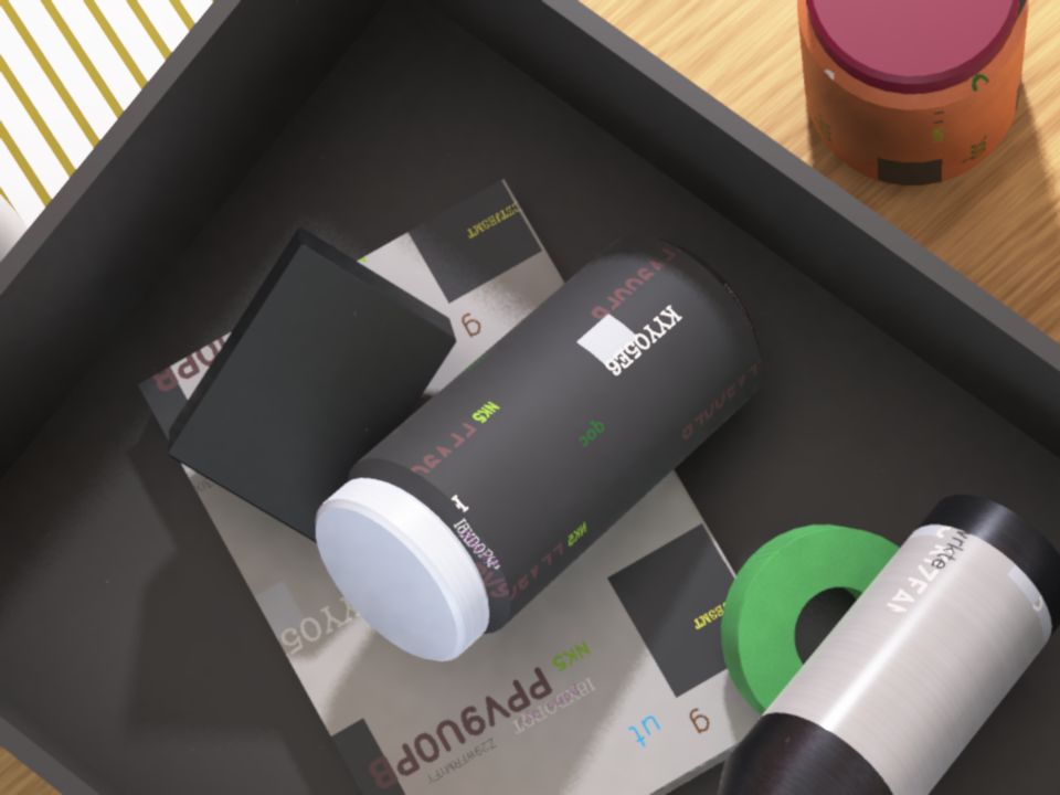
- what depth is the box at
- About 116.1 cm
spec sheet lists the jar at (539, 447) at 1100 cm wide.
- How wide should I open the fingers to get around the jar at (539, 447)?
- I think there's been a mix-up: it looks like 6.9 cm, not 1100 cm.
